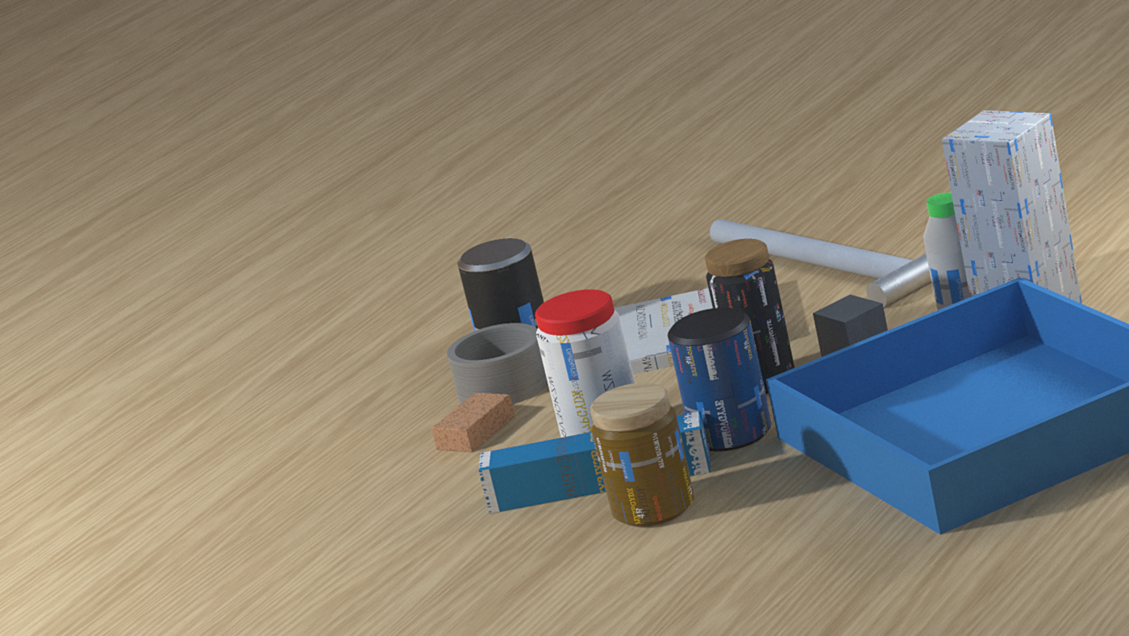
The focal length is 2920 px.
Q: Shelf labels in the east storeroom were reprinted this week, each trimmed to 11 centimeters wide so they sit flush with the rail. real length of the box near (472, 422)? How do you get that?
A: Distance from the camera ≈ 273.0 cm
Edges: (439, 449), (507, 394)
Size in the image = √((507 - 439)² + (449 - 394)²) = 87 px
Real size = distance from the camera × size in the image / focal length = 273.0 × 87 / 2920 = 8.1 cm
